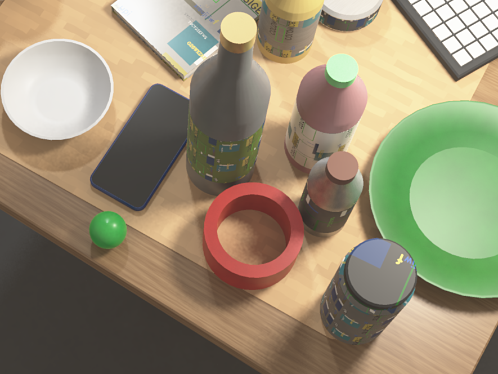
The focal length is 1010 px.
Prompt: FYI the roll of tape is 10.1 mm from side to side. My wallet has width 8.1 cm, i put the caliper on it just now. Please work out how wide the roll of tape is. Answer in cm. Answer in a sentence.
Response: That 10.1 mm doesn't fit this picture. I'd estimate 10.1 cm.

